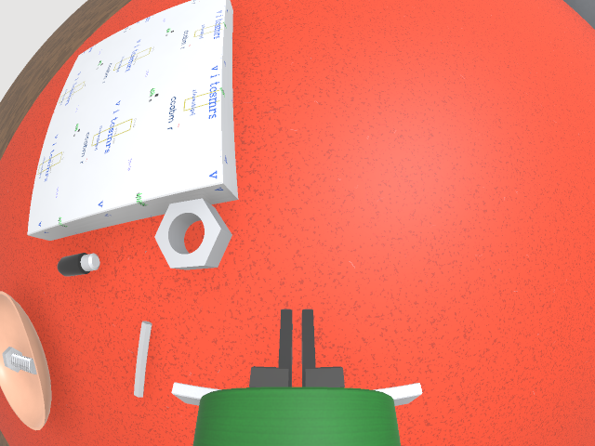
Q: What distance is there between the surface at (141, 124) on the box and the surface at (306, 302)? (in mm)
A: about 159 millimetres
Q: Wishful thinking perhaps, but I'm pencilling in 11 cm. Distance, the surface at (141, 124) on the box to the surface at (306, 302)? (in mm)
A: about 159 millimetres
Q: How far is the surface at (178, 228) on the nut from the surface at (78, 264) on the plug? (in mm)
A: about 95 millimetres
